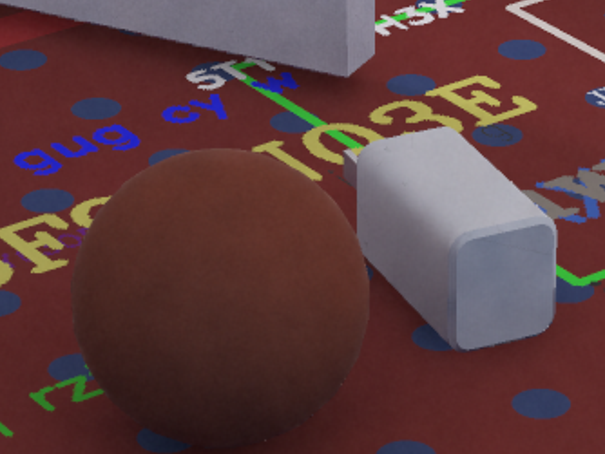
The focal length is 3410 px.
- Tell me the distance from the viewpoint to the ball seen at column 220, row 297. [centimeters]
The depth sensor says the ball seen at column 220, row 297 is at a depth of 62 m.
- 62 m can't be right. It looks like about 61.9 centimetres.
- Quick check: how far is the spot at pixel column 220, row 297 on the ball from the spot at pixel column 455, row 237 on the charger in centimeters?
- Approx. 7 centimetres.
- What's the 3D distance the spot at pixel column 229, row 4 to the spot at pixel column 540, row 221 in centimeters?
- Approx. 14.2 centimetres.
